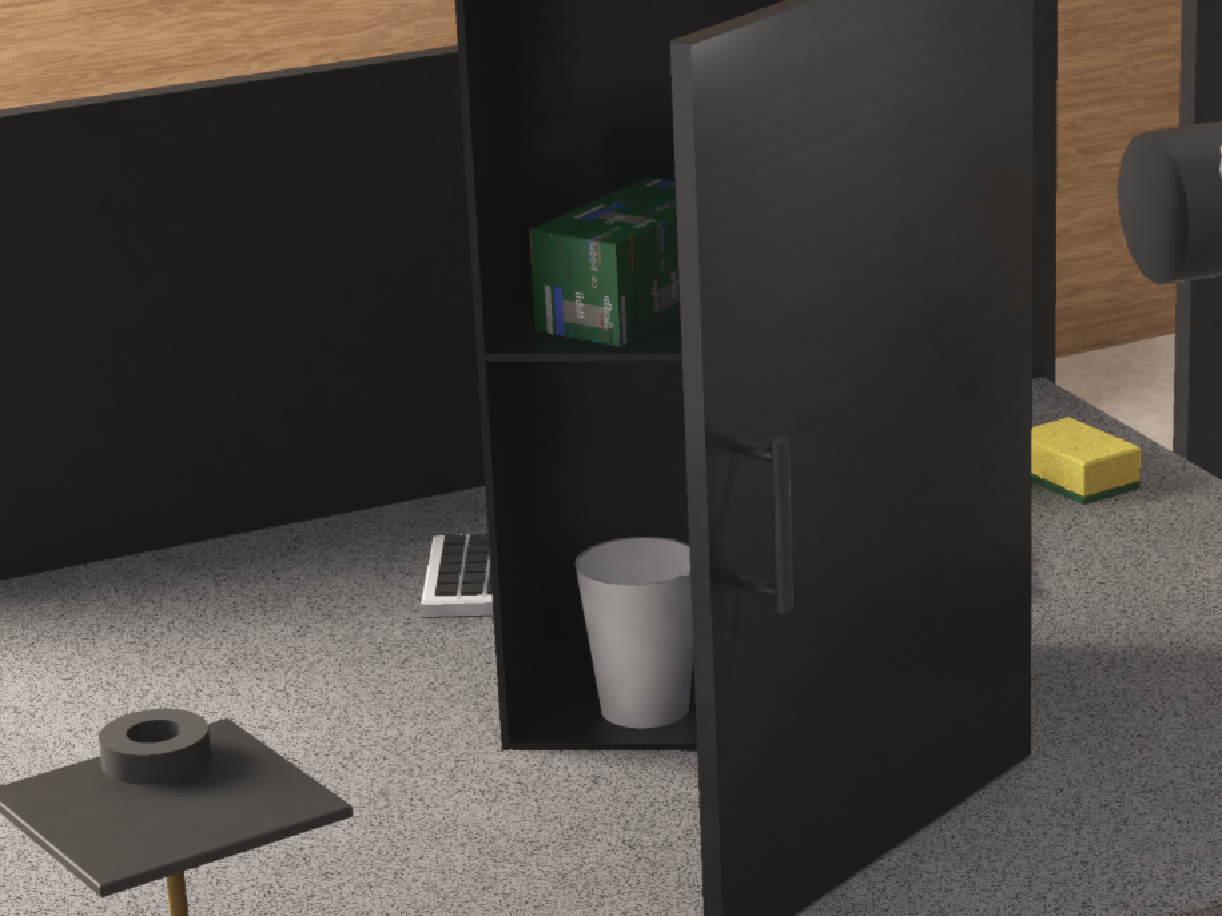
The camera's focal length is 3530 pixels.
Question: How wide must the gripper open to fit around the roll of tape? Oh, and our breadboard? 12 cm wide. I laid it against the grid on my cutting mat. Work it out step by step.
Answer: Distance from the camera: about 203.7 cm
Edge pixels: (100, 752), (209, 740)
Span in the image = sqrt((209 - 100)^2 + (752 - 740)^2) = 110 px
Physical span = distance from the camera * span in the image / focal length = 203.7 * 110 / 3530 = 6.3 cm
